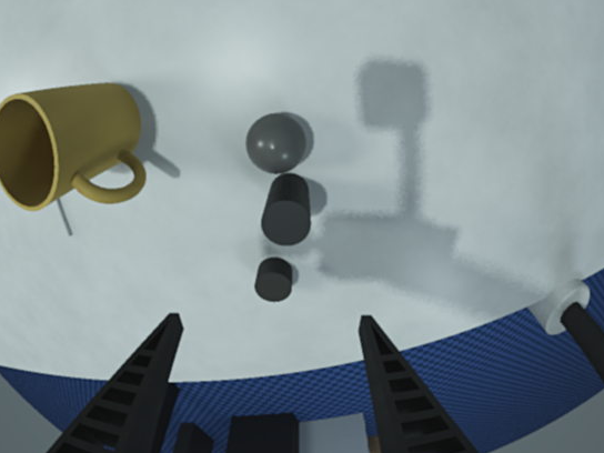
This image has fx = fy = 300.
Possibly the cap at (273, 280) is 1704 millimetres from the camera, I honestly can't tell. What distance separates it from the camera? 249 millimetres
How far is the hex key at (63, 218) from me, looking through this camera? 246 millimetres
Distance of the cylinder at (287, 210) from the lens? 182 millimetres
